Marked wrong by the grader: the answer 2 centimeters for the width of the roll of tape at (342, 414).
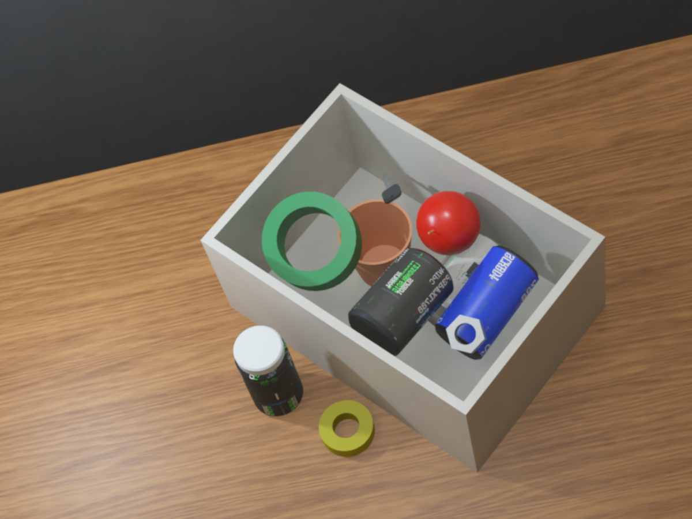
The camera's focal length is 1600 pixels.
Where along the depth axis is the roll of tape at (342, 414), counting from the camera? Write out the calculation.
True size: about 6.3 cm
Endpoints: (321, 437), (372, 420)
Size in pixels = sqrt((372 - 321)^2 + (437 - 420)^2) = 54 px
Distance = focal length * true size / size in pixels = 1600 * 6.3 / 54 = 186.7 cm
